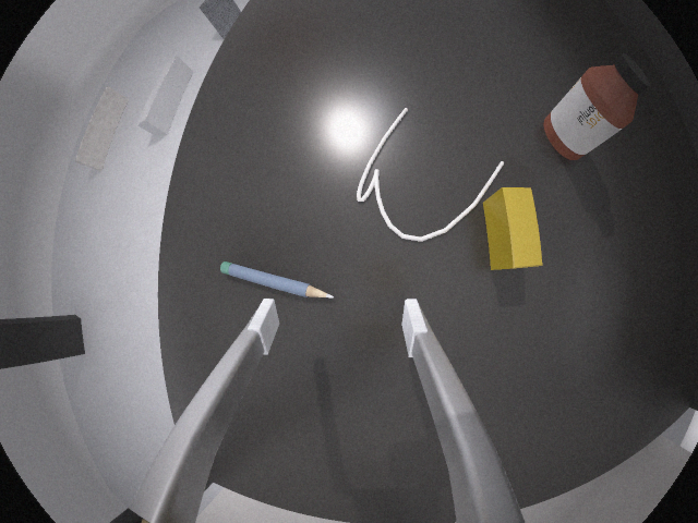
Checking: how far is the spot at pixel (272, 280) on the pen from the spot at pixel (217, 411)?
12.5 cm
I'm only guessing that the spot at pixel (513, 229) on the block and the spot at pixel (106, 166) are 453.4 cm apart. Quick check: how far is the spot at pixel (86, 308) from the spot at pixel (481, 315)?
279.9 cm
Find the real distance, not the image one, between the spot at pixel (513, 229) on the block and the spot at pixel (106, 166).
279.7 cm
